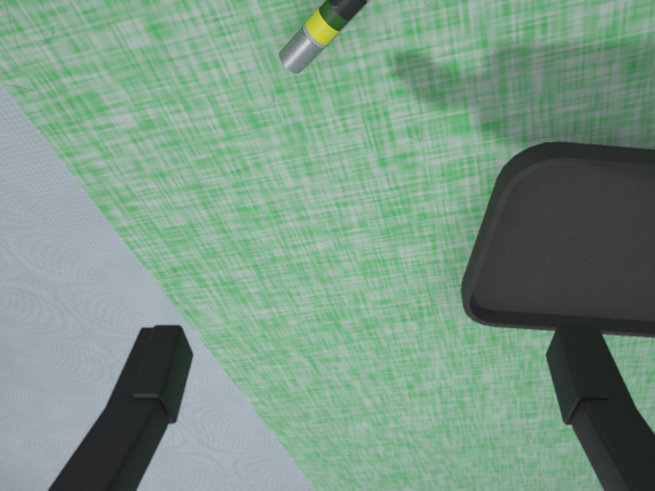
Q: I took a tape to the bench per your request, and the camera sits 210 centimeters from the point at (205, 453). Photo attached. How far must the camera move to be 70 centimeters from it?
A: 140 centimeters
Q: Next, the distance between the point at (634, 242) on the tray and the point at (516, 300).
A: 8.6 centimeters
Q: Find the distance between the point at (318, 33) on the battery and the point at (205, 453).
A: 210.2 centimeters
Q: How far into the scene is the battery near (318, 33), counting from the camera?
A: 24.5 centimeters
